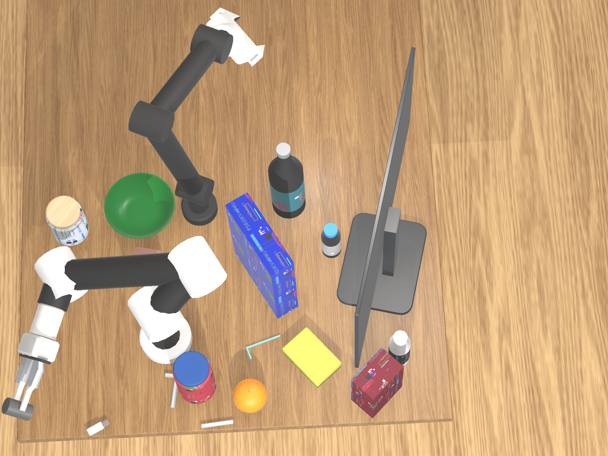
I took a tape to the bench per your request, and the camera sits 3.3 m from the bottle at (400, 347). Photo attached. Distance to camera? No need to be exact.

3.3 m

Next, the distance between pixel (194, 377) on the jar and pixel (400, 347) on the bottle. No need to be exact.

approx. 0.4 m

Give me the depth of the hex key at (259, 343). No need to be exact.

approx. 3.4 m

